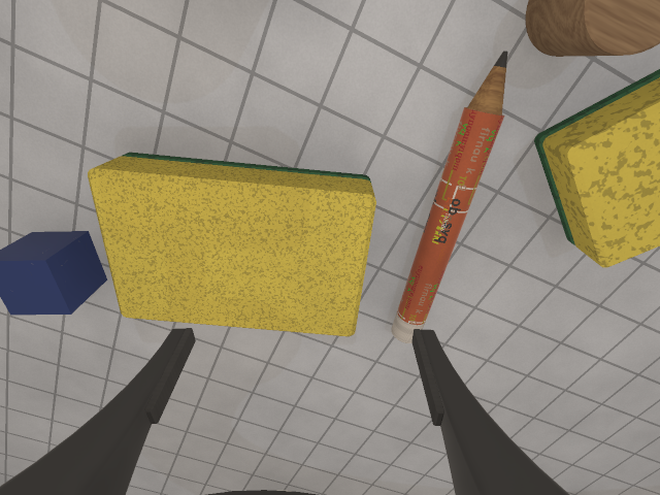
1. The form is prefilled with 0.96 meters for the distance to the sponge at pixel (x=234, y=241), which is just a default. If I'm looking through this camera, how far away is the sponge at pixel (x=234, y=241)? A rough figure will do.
About 0.14 meters.
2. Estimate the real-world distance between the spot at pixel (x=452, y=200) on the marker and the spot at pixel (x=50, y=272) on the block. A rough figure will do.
About 0.17 meters.
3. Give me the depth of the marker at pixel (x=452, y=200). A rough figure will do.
About 0.14 meters.
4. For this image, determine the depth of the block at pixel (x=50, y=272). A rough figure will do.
About 0.15 meters.
